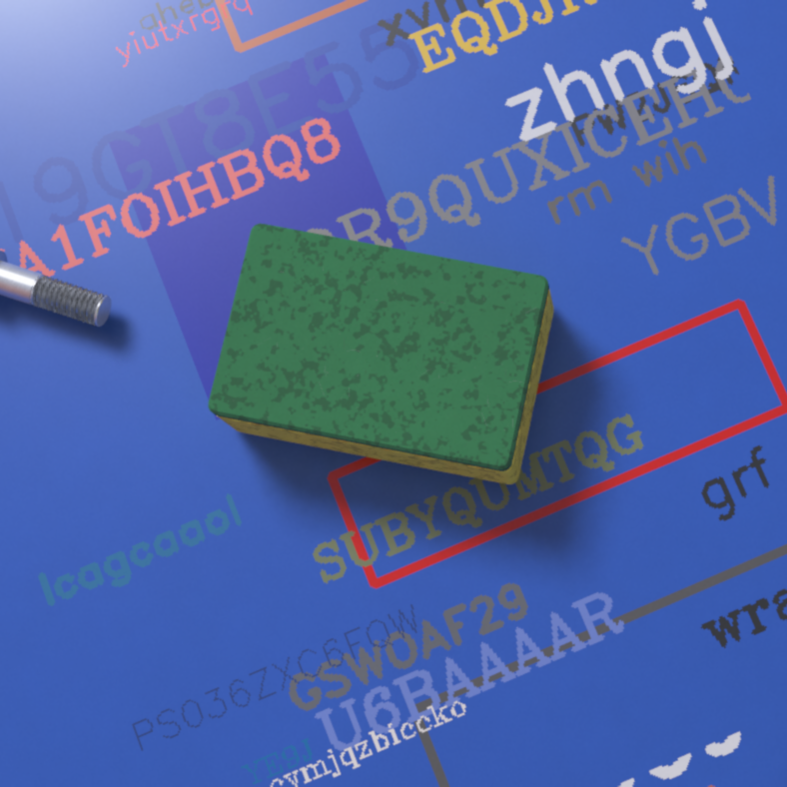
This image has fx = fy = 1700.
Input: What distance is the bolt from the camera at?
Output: 600 millimetres
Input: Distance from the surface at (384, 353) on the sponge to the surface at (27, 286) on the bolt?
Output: 136 millimetres
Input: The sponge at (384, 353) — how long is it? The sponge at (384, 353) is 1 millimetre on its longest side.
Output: About 106 millimetres, going by the photo. Is 1 millimetre a typo?
